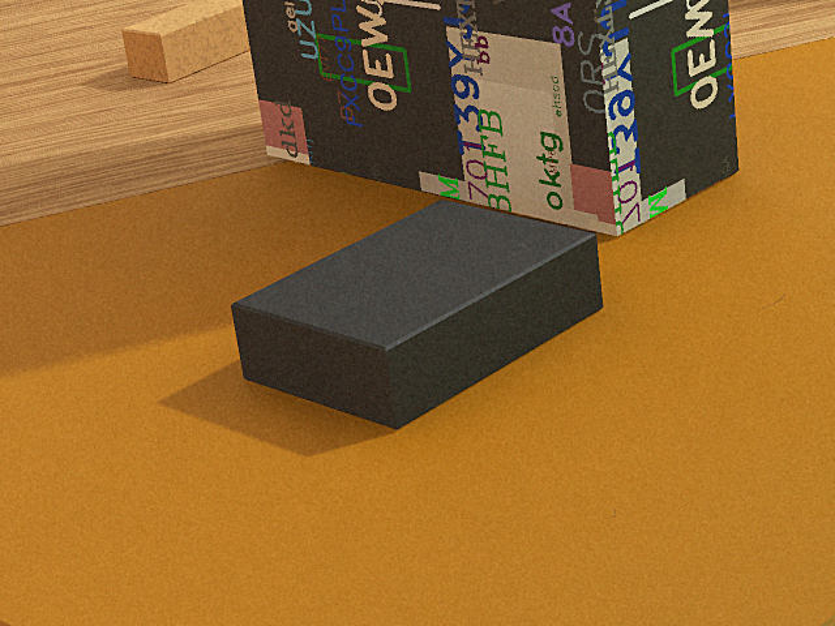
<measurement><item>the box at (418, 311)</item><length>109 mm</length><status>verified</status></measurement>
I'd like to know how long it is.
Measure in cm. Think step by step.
Real size = 10.9 cm (from the question)
There's nothing to calculate: the length is 10.9 cm.
